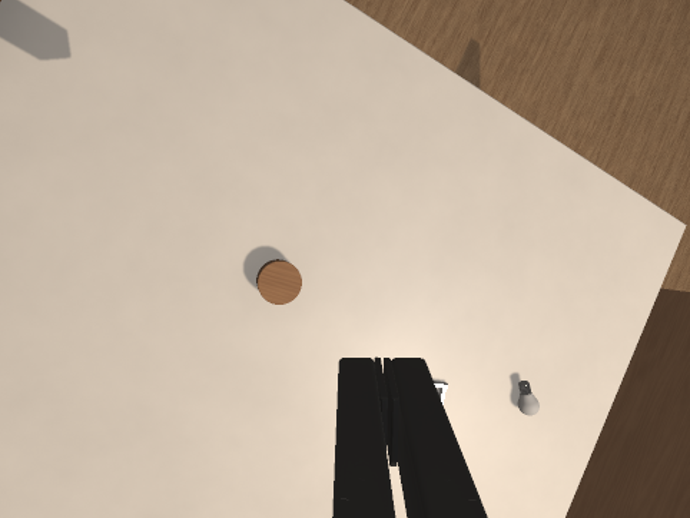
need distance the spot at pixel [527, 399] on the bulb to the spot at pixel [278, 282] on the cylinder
30 centimetres
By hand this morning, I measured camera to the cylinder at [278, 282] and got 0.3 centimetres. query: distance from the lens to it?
That 0.3 centimetres doesn't fit this picture. I'd estimate 39.3 centimetres.
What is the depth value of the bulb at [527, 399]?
47.4 centimetres
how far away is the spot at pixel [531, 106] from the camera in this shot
153.4 centimetres
